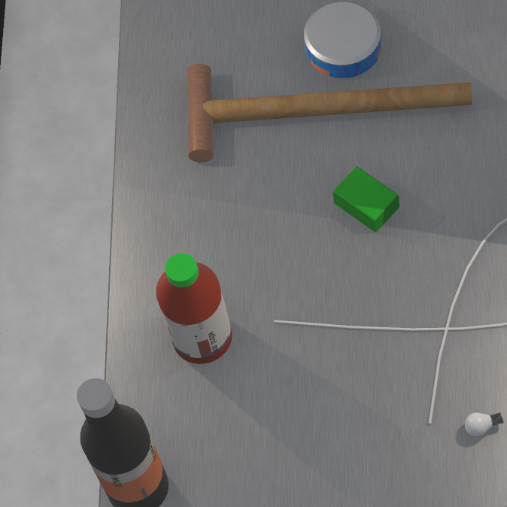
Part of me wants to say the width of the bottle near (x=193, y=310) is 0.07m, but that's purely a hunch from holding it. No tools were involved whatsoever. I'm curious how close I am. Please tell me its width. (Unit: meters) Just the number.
0.06

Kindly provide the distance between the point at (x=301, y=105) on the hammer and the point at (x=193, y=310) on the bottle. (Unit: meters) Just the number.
0.32

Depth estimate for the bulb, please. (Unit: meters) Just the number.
1.68

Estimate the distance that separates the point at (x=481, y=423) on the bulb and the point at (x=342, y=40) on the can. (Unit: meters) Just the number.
0.47

